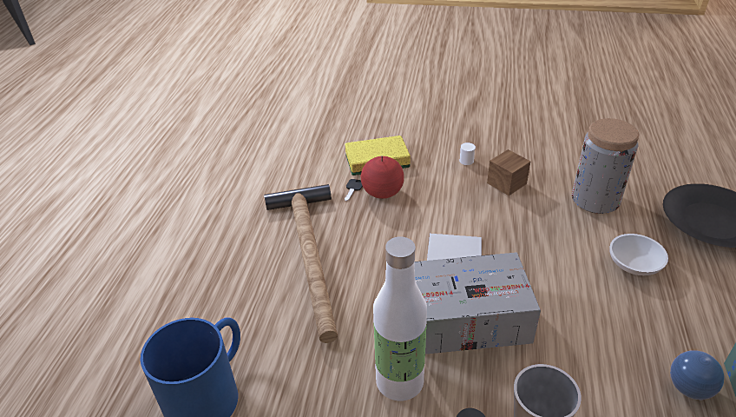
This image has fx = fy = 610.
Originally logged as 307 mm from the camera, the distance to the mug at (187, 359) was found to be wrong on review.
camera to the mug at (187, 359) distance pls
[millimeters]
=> roughly 762 mm
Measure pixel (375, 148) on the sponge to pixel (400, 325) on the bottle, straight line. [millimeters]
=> roughly 514 mm
